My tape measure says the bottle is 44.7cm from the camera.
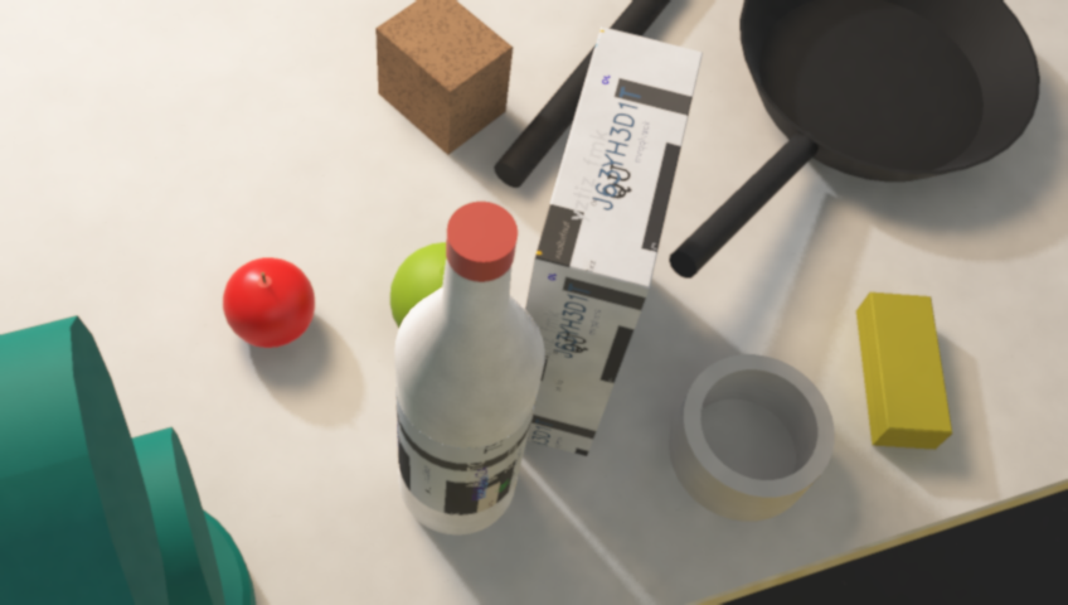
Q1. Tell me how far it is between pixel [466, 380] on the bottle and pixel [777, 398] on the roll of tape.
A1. ~24.5cm

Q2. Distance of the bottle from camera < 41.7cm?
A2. nope

